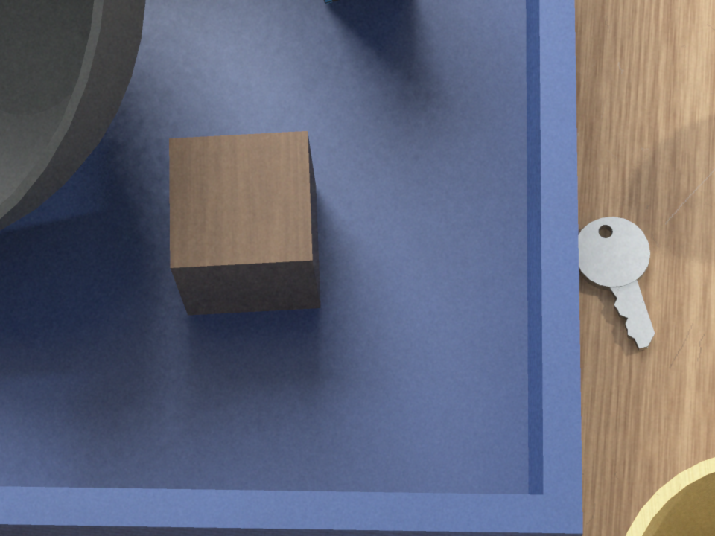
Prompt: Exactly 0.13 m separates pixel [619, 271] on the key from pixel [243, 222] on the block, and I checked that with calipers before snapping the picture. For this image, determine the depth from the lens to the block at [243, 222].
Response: 0.595 m

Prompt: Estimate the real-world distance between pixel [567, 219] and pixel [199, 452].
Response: 0.152 m

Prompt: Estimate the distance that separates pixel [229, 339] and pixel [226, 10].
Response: 0.124 m

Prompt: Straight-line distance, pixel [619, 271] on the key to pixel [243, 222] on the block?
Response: 0.13 m

